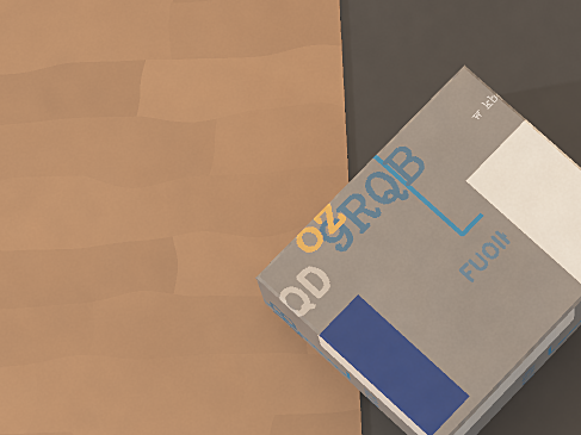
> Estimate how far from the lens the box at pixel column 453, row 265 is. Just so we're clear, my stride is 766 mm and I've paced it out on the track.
769 mm
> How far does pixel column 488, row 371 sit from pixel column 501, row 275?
26 mm
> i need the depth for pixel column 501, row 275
767 mm
